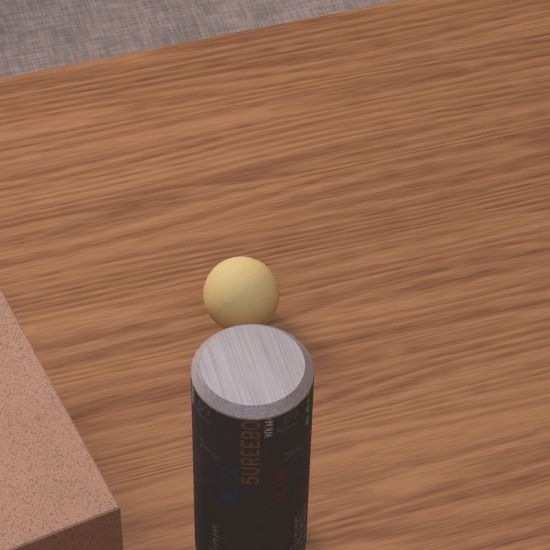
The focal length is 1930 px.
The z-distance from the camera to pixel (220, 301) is 99.1 cm.
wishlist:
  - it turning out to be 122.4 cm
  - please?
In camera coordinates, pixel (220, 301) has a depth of 99.1 cm.
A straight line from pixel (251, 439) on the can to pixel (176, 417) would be 16 cm long.
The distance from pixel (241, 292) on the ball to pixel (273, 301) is 2 cm.
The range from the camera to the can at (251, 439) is 82.2 cm.
